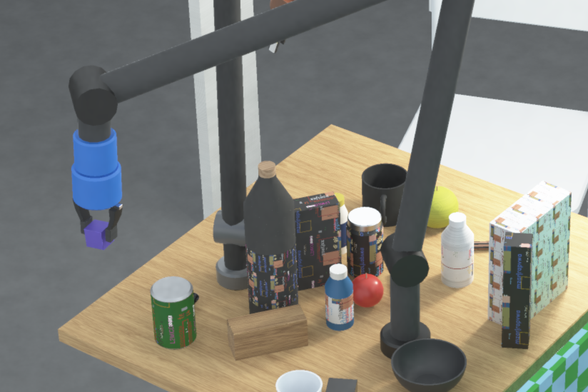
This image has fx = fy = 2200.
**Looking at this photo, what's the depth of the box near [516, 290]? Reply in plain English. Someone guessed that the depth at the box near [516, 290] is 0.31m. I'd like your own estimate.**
Roughly 3.74m from the viewpoint.

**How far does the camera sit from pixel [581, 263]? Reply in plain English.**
4.01m from the camera.

